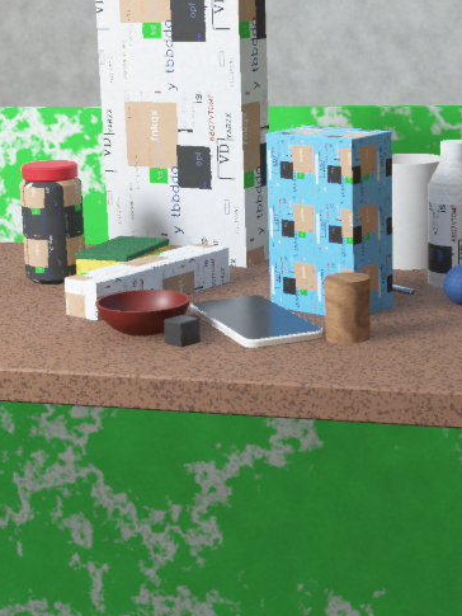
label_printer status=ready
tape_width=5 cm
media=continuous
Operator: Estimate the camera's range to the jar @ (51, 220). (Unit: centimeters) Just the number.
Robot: 150
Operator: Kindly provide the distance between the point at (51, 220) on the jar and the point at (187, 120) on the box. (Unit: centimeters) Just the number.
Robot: 19
